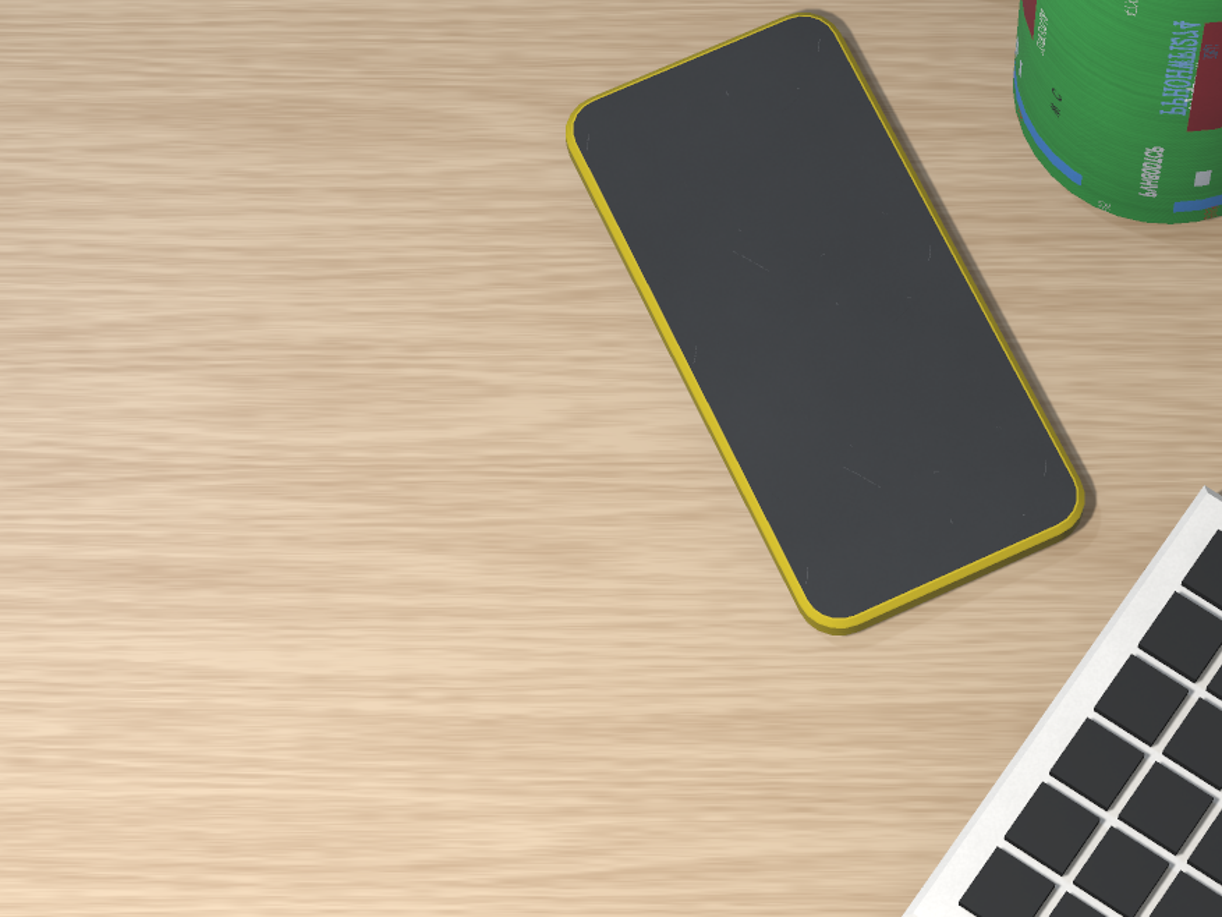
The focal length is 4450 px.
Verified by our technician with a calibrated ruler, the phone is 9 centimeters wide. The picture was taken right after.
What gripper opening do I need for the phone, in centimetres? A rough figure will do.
9 centimeters

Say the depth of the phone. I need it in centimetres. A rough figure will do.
approx. 130 centimeters

